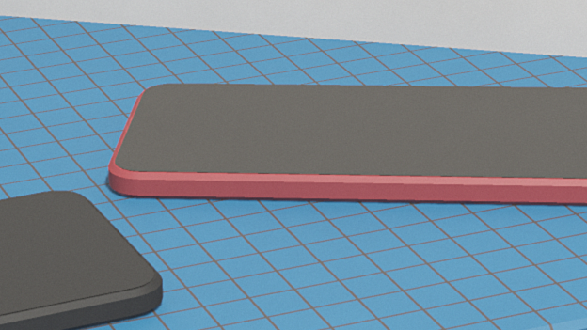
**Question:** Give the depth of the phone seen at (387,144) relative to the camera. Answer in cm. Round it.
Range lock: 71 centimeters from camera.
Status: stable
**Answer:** 71 centimeters

